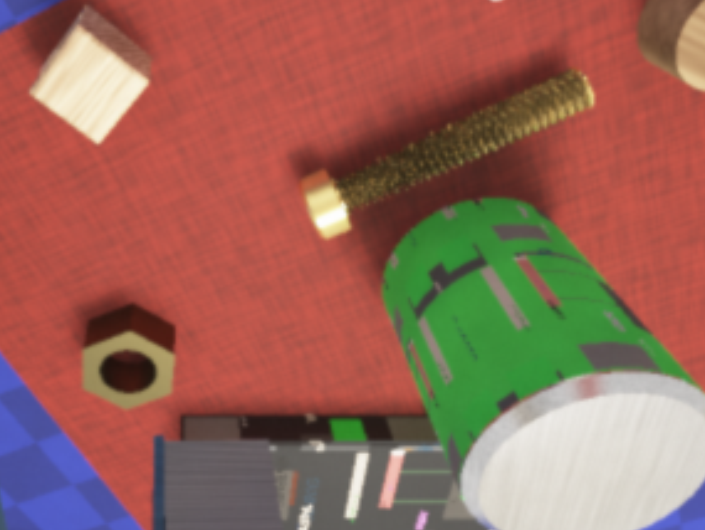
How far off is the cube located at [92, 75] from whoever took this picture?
0.21 meters
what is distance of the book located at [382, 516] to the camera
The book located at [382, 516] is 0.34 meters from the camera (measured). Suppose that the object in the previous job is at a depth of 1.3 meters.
0.34 meters
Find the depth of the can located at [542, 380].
0.2 meters
